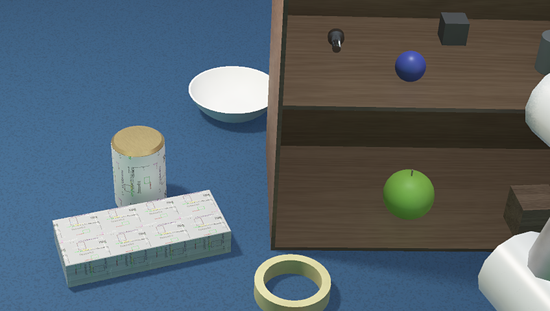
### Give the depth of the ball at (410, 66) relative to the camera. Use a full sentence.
The ball at (410, 66) is at a depth of 1171 mm.

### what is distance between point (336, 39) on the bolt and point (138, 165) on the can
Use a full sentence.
Measured in 3D, the distance from point (336, 39) on the bolt to point (138, 165) on the can is 320 mm.

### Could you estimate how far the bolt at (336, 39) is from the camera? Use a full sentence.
The bolt at (336, 39) has a depth from the camera of 1248 mm.

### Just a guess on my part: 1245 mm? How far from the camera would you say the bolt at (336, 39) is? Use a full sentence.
The bolt at (336, 39) has a depth from the camera of 1248 mm.

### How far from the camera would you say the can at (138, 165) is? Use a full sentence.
Measured from the camera, the can at (138, 165) is 1268 mm away.

